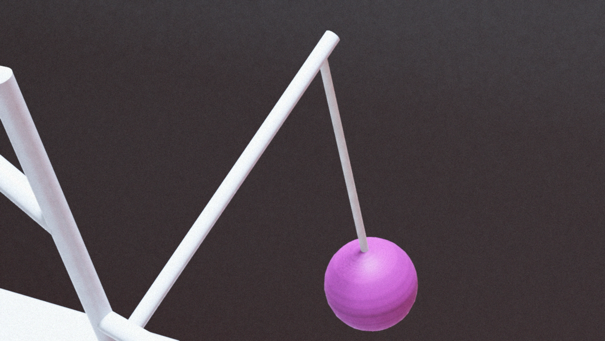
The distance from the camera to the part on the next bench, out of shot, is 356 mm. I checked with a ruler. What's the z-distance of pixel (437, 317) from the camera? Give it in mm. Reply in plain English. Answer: Roughly 1169 mm.
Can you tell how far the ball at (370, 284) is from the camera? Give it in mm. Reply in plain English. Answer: Roughly 570 mm from the viewpoint.
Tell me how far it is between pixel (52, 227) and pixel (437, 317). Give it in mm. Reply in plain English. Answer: They're about 777 mm apart.
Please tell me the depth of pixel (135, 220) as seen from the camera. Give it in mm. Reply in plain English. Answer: Somewhere near 1300 mm.
